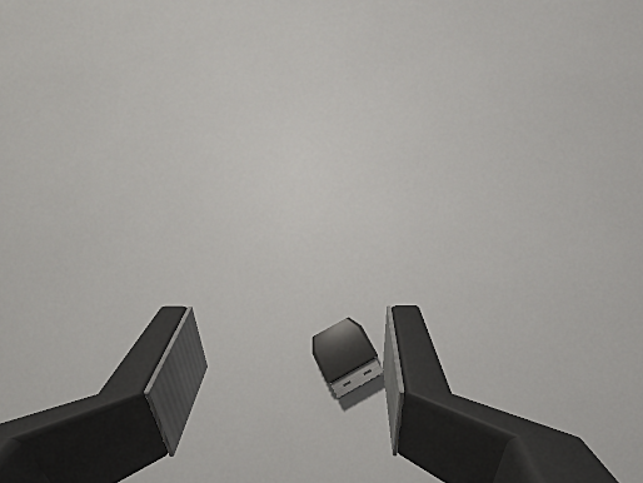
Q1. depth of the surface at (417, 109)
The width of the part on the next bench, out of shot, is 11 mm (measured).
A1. The surface at (417, 109) sits about 220 mm away.

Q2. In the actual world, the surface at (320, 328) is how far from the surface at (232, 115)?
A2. It comes to 136 mm.

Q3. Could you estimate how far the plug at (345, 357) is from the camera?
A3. Roughly 161 mm.

